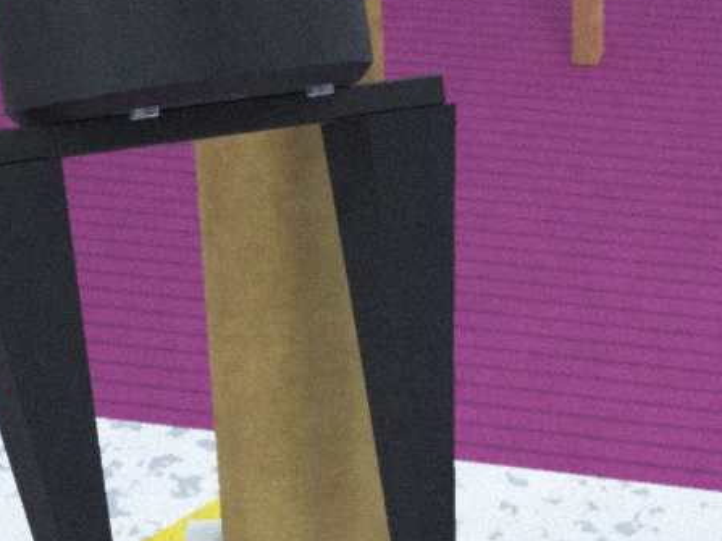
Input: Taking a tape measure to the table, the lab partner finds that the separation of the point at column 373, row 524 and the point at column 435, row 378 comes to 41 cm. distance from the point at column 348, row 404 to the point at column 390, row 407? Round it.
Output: 37 cm
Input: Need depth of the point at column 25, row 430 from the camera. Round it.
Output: 51 cm
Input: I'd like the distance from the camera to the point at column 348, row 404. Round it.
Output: 93 cm
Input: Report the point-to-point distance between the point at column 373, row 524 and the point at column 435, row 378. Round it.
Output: 41 cm
